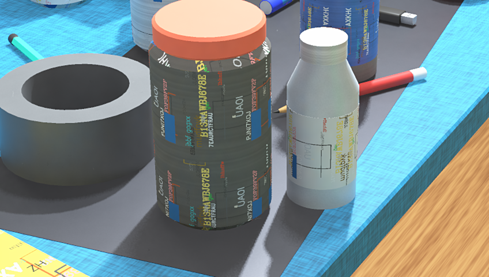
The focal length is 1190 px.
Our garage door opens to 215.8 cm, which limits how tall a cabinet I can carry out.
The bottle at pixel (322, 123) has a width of 4.6 cm.
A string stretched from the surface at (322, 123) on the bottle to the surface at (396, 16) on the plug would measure 32.8 cm.
